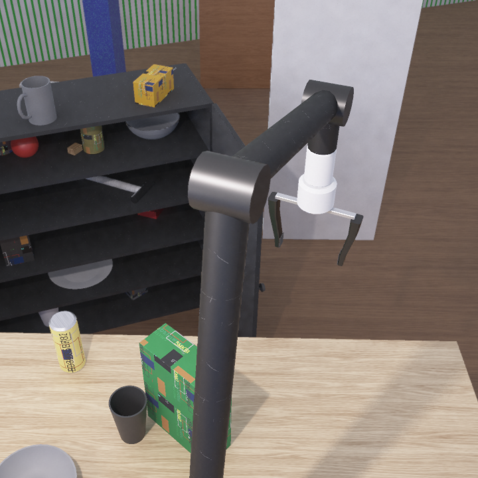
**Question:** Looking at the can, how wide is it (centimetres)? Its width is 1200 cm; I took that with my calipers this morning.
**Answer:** That 1200 cm doesn't fit this picture. I'd estimate 5 cm.

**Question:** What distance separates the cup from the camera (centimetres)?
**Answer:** about 114.8 cm

